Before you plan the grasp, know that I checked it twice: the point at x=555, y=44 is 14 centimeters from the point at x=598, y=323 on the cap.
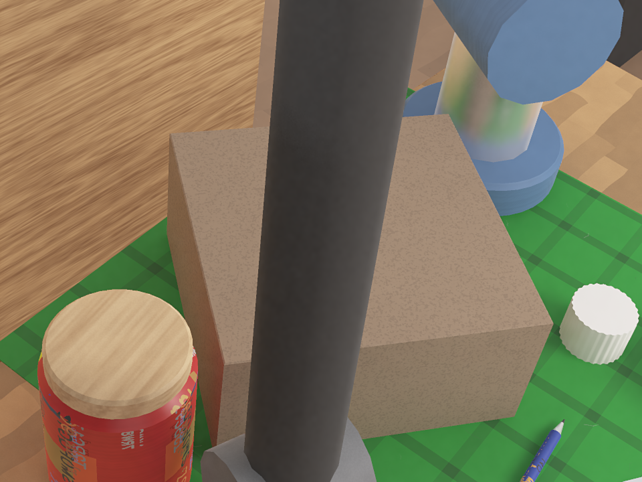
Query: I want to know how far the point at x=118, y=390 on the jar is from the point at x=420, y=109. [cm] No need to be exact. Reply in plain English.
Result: Straight line: 30 centimeters.
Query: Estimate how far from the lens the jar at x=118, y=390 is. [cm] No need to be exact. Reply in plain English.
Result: 40 centimeters from the camera.
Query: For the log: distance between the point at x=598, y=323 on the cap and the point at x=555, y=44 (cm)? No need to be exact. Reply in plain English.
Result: 14 centimeters, as you mentioned.
